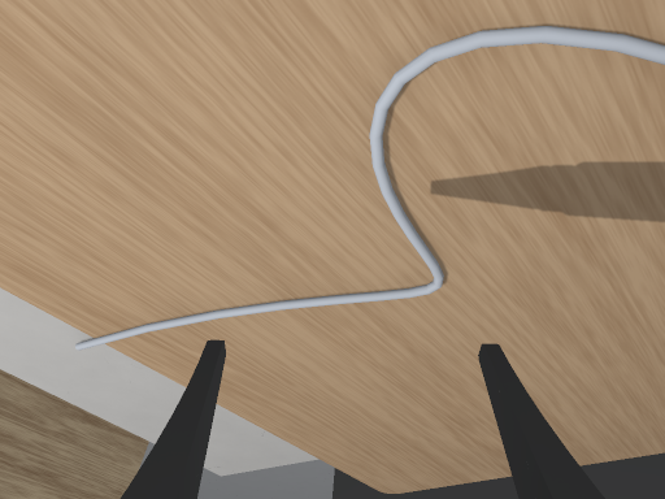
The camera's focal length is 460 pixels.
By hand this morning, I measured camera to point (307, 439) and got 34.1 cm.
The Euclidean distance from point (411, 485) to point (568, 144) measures 33.7 cm.
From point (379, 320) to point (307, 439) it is 16.2 cm.
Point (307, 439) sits 34.1 cm from the camera.
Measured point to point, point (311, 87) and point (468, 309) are 12.8 cm apart.
